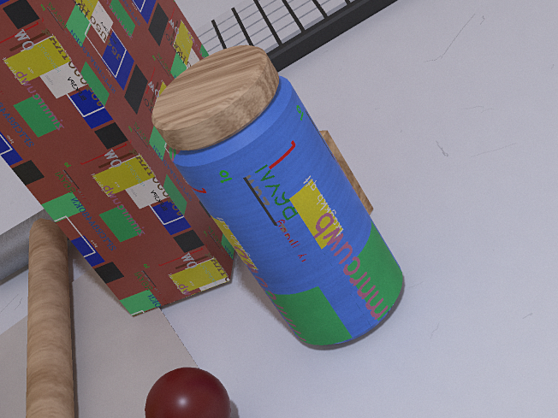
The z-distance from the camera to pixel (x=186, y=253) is 23.6 in.
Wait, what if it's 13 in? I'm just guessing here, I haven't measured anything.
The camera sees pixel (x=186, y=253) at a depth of 23.6 in.
